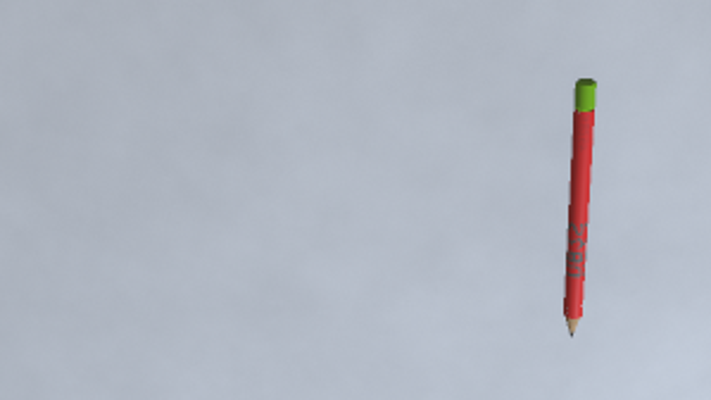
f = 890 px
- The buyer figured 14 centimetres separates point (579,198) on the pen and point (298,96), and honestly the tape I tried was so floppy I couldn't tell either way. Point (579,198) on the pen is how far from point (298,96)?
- 11.7 centimetres
